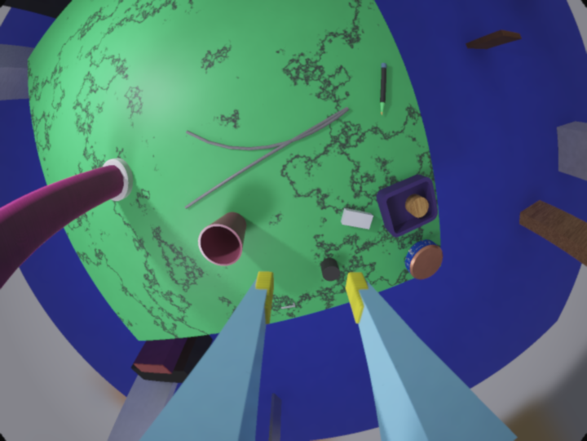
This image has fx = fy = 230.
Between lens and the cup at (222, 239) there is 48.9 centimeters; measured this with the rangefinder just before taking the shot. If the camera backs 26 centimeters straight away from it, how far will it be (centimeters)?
74.9 centimeters
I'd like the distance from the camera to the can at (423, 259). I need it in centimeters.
49.7 centimeters
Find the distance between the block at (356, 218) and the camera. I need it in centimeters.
48.6 centimeters
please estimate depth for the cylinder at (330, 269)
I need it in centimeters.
50.6 centimeters
